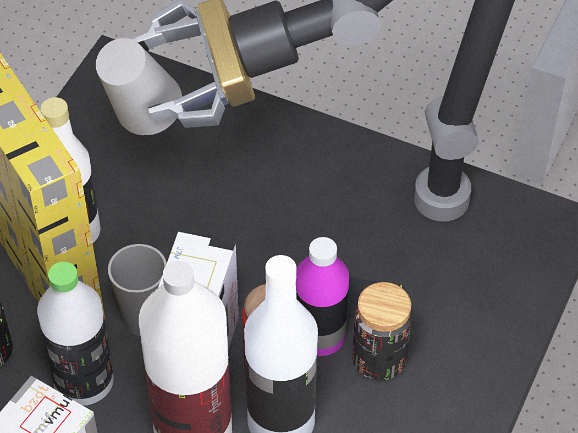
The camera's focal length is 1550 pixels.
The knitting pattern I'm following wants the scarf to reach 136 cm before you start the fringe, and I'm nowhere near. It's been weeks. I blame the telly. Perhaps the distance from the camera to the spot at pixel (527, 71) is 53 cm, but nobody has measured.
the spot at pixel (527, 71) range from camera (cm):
333
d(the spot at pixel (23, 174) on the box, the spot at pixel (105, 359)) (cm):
25
